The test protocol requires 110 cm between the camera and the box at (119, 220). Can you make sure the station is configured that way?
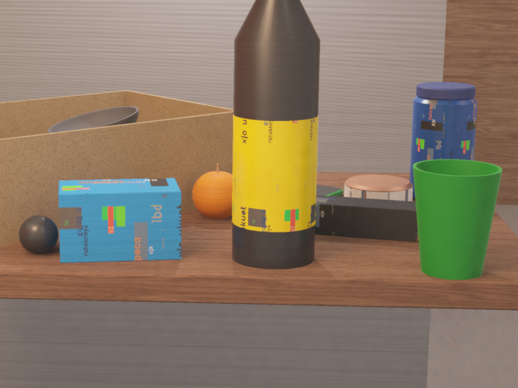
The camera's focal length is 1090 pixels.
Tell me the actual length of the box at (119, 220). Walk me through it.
Depth ≈ 114.8 cm
Edge pixels: (59, 221), (180, 218)
Size in pixels = √((180 − 59)² + (221 − 218)²) = 121 px
True size = depth × size in pixels / focal length = 114.8 × 121 / 1090 = 12.7 cm
